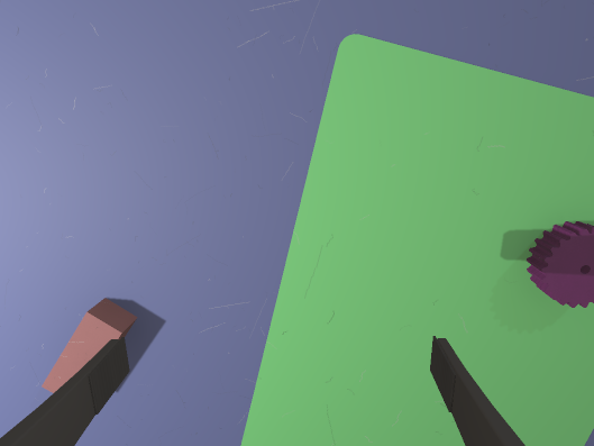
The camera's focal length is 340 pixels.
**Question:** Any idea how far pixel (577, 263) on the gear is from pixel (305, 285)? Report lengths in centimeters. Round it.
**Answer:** 17 cm.

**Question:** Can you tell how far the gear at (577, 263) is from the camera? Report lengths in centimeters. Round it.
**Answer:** 19 cm.

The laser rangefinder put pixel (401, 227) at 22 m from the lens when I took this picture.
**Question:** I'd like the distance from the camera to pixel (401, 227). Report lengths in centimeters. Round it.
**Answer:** Roughly 22 cm. The 22 m figure must have the wrong number or unit.

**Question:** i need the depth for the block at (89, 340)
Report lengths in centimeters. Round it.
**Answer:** 24 cm.

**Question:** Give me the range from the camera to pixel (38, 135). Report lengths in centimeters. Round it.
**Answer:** 22 cm.

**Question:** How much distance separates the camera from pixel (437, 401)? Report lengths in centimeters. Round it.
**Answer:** 25 cm.

